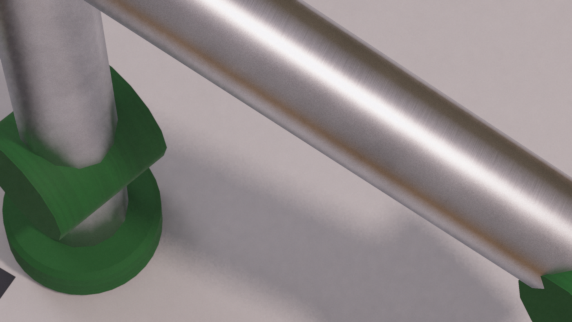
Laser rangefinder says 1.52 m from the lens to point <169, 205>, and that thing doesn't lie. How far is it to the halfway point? 0.76 m.
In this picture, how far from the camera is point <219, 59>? 1.144 m.
